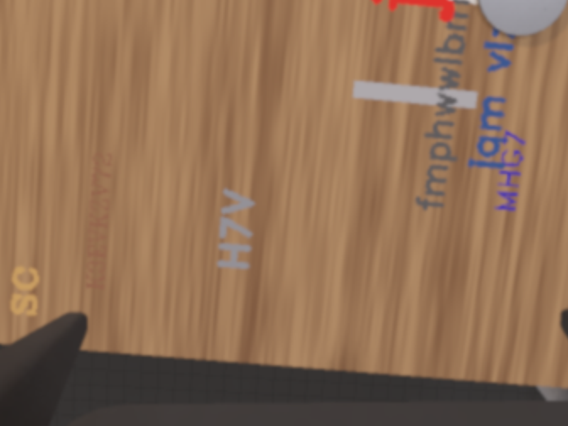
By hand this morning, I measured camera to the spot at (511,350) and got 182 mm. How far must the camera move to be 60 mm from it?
That would be 122 mm.
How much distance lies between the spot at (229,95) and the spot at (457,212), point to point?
I get 53 mm.
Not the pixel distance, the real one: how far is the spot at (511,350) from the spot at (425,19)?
Straight line: 73 mm.
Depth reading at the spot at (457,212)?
The camera is 174 mm from the spot at (457,212).
